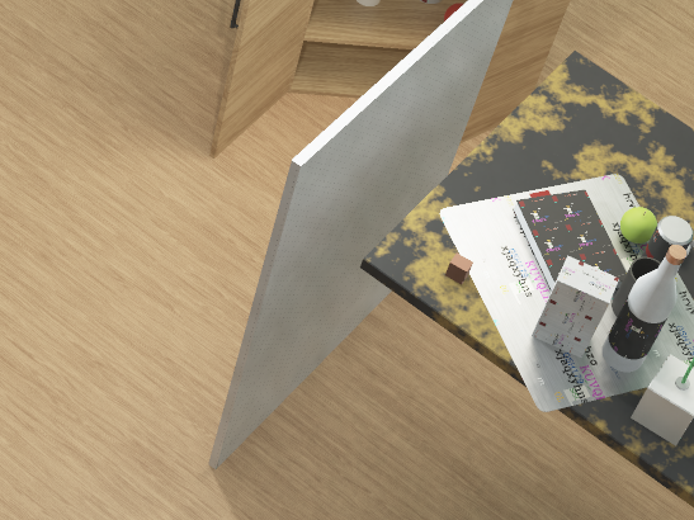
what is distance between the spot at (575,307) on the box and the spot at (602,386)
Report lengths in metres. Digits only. 0.16
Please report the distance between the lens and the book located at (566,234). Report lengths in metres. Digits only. 3.65
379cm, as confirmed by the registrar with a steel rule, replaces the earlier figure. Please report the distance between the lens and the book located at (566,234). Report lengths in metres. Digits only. 3.79
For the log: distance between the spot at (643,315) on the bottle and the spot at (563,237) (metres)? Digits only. 0.31
